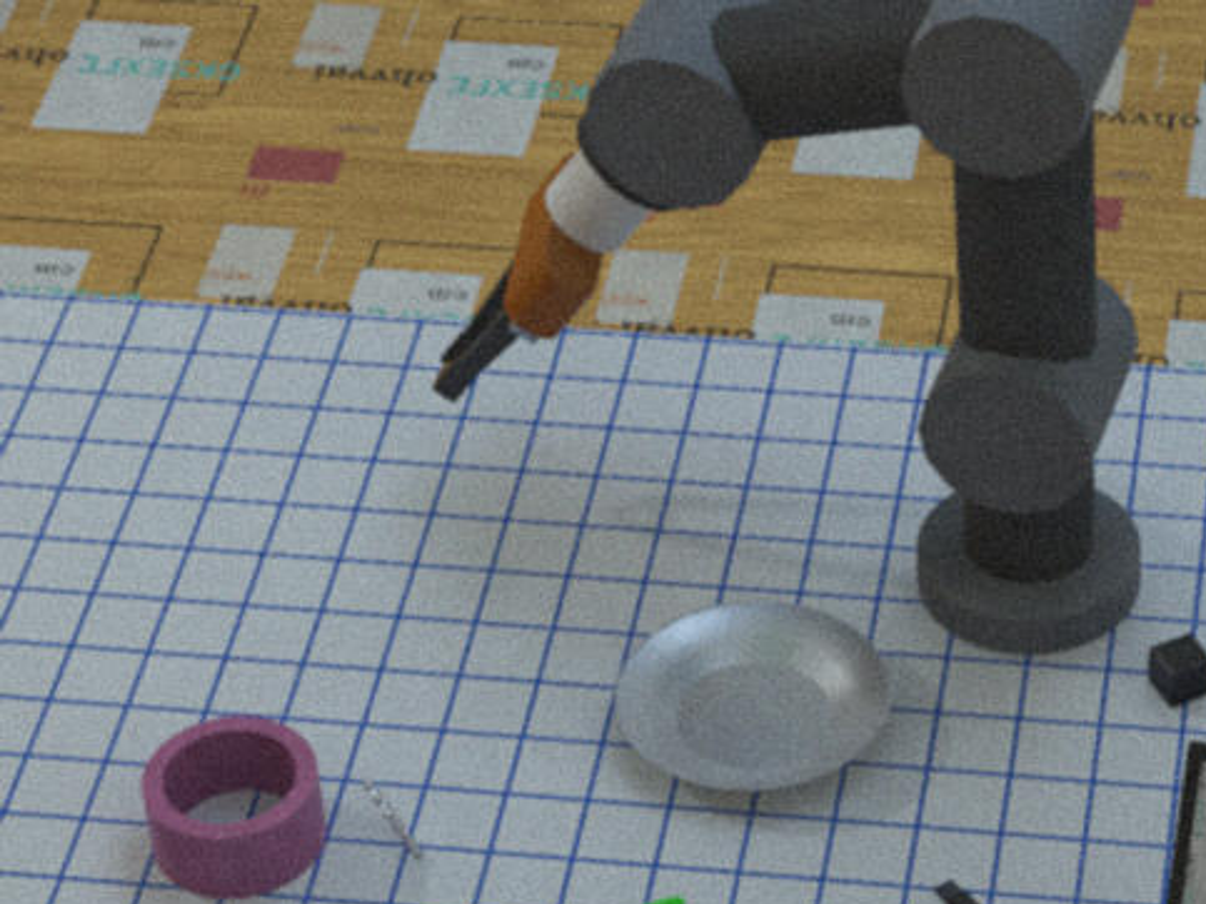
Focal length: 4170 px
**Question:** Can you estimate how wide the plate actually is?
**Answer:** 0.16 meters

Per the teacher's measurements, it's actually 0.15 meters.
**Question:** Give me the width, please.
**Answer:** 0.15 meters

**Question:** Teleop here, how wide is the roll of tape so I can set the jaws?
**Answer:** 0.09 meters

